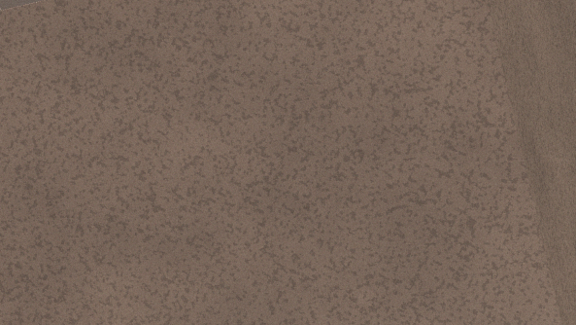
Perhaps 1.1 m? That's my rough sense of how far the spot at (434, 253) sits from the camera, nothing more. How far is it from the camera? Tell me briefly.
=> 0.948 m from the camera.
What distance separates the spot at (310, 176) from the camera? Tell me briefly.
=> Maybe 0.954 m.
